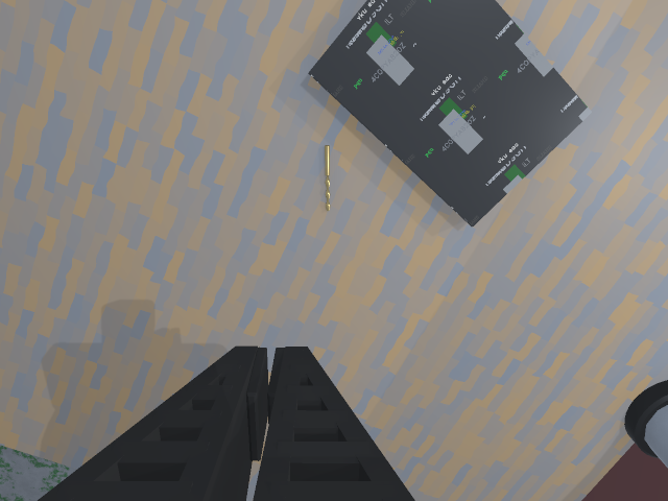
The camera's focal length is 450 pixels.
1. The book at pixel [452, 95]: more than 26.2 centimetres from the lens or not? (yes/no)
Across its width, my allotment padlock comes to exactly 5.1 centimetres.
Yes
